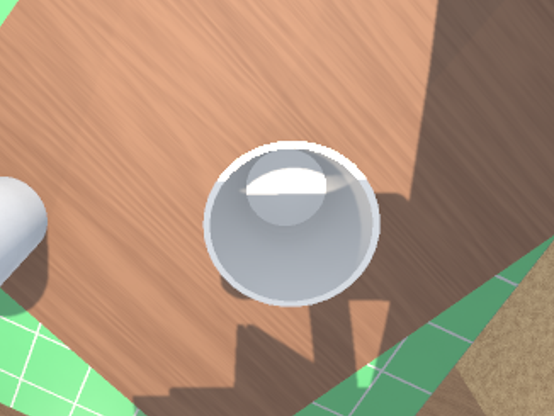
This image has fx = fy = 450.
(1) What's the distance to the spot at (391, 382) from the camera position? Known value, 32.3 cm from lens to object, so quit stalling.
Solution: 32.3 cm
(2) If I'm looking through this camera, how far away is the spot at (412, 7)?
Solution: 25.9 cm
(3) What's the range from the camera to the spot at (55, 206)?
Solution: 28.5 cm
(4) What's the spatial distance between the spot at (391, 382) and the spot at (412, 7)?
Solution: 23.8 cm
